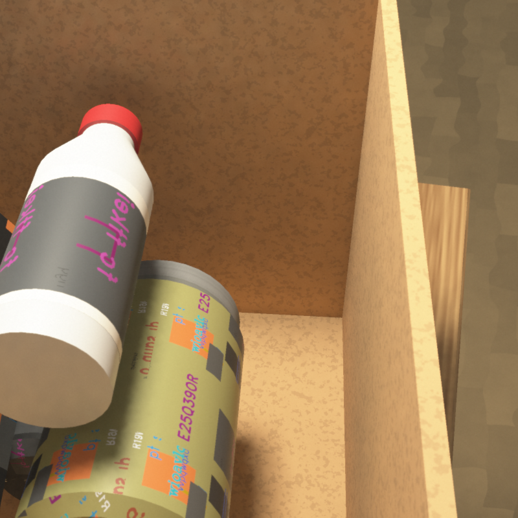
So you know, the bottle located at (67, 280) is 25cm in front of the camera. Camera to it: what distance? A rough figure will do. 25cm
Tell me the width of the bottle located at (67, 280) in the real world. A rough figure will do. 4cm
